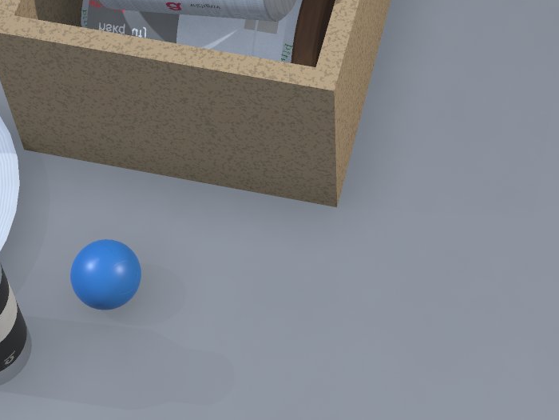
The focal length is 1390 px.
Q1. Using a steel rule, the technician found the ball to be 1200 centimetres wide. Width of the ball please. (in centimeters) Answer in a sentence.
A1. 1200 centimetres can't be right. It looks like about 3.9 centimetres.

